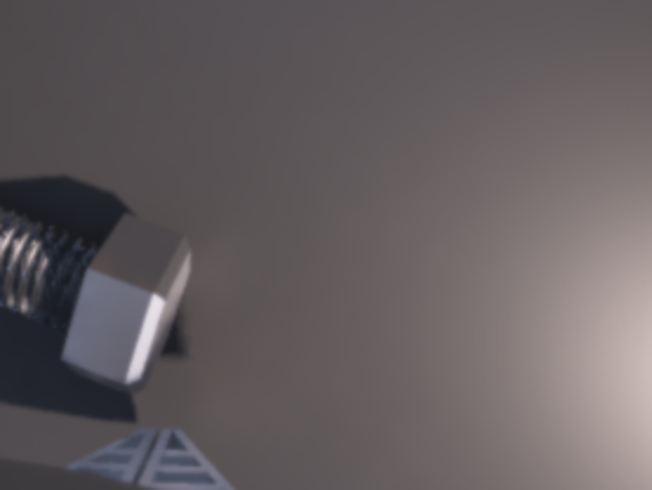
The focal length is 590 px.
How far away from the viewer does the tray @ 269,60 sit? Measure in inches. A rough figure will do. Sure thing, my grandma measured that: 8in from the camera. 8
